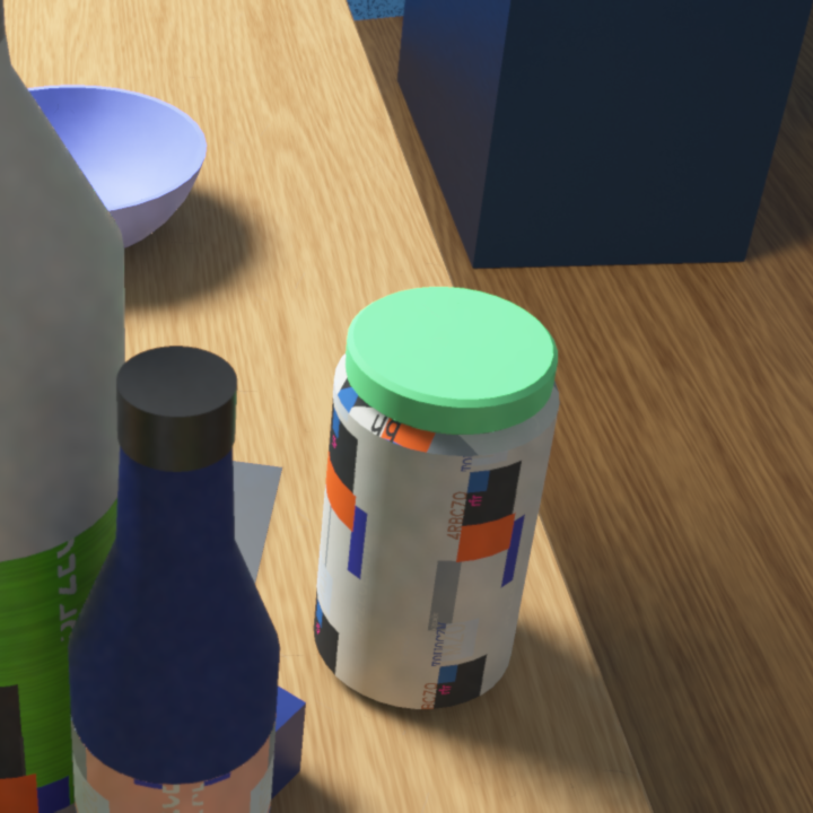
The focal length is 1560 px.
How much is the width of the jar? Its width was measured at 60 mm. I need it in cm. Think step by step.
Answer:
Physical span ≈ 6.0 cm (from the question)
No estimate is needed, so the answer is 6.0 cm.
